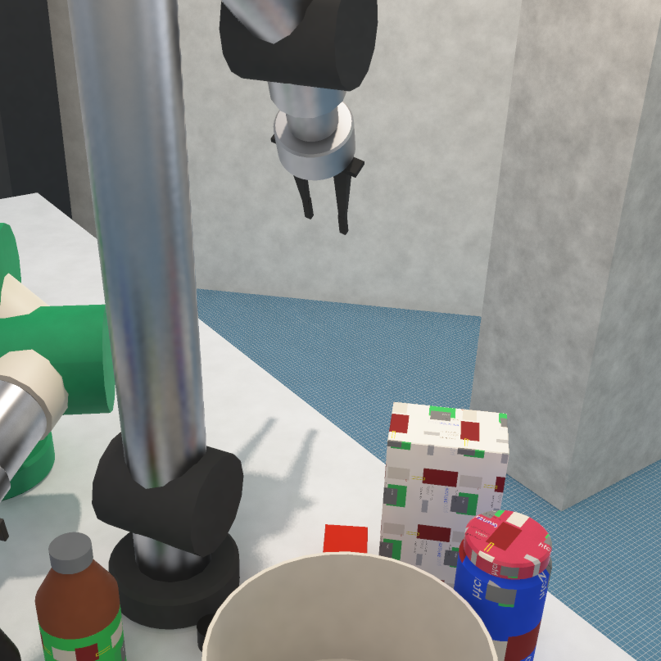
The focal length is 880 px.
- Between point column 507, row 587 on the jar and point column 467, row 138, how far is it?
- 2.239 m
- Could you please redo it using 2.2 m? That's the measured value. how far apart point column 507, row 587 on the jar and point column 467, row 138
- 2.2 m, as you mentioned.
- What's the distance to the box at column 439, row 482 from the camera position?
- 0.724 m from the camera.
